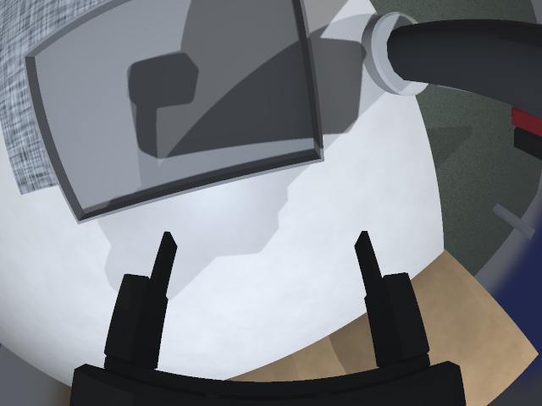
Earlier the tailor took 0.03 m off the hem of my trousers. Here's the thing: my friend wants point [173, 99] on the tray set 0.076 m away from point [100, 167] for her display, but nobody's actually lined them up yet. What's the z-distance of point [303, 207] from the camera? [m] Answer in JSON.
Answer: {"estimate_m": 0.243}
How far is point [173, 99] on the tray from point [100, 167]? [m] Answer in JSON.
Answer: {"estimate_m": 0.096}
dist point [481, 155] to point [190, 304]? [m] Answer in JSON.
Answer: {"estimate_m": 2.484}
